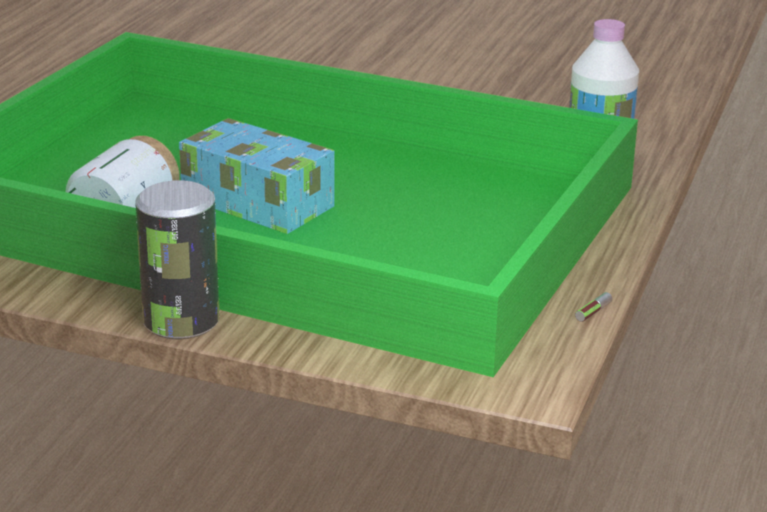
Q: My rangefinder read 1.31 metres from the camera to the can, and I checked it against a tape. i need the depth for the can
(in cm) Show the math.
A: Distance = 131.0 cm (from the question)
No estimate is needed, so the answer is 131.0 cm.
